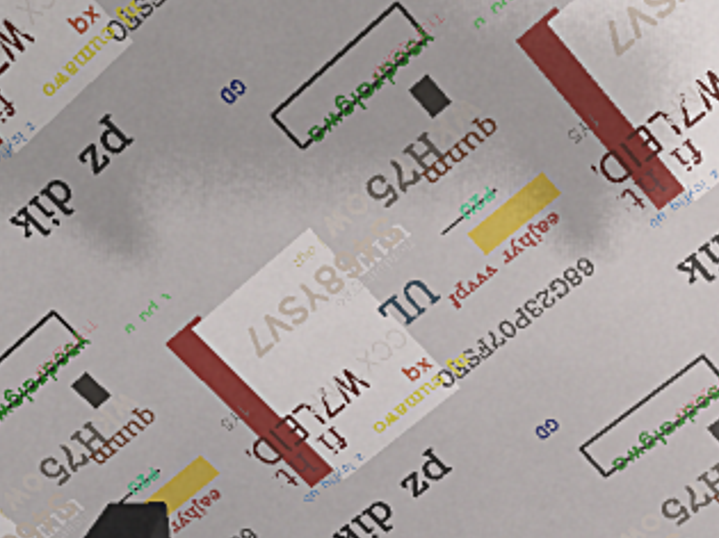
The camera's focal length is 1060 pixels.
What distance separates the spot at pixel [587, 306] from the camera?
Around 19.9 centimetres.
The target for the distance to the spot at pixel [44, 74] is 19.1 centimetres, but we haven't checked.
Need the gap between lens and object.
Maybe 19.5 centimetres.
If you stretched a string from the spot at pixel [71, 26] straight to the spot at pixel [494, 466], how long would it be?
Close to 11.5 centimetres.
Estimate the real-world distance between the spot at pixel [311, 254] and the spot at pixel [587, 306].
About 5.3 centimetres apart.
